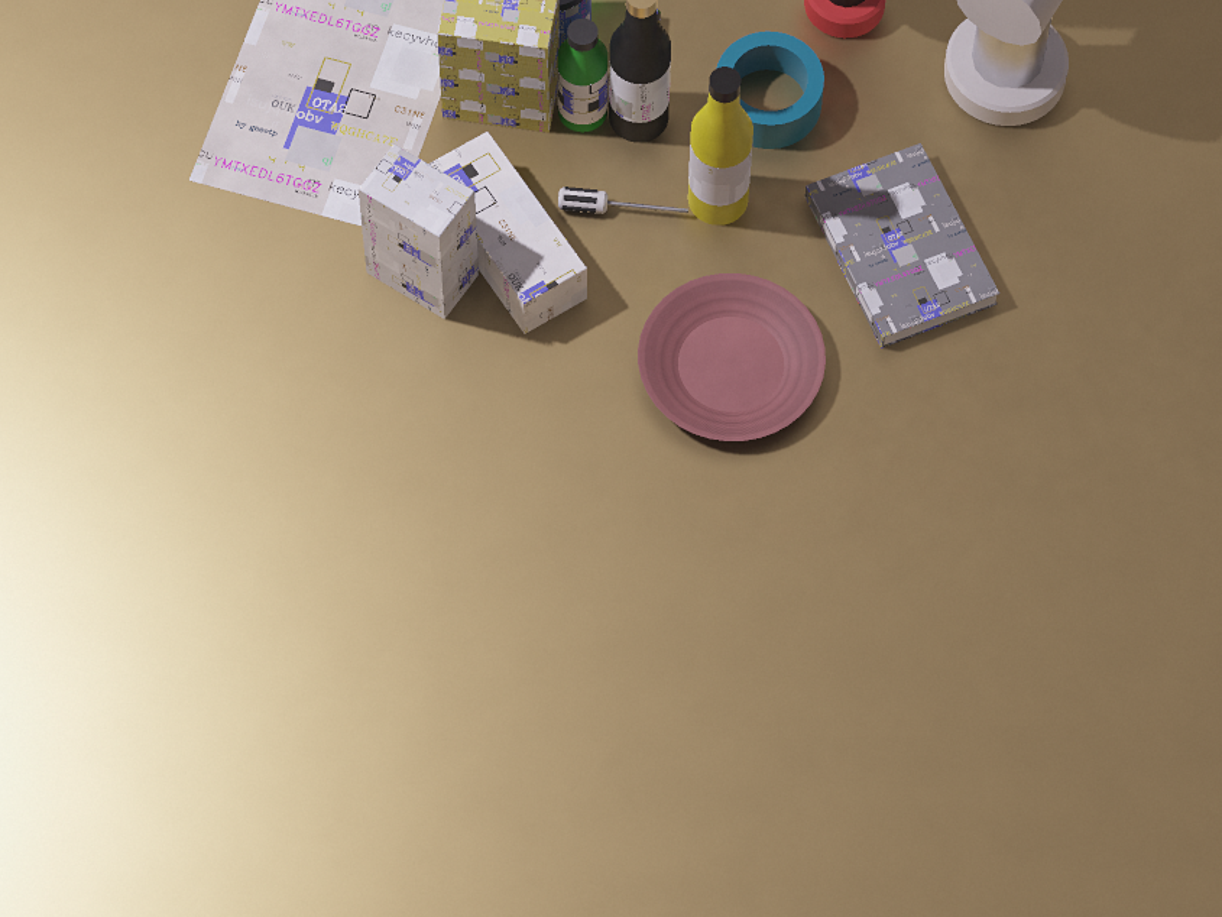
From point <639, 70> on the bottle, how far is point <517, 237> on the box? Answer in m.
Roughly 0.2 m
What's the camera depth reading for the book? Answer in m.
Roughly 3.95 m
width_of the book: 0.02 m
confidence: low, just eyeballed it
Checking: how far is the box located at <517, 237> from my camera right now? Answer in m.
Roughly 3.91 m
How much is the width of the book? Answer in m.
Roughly 0.13 m
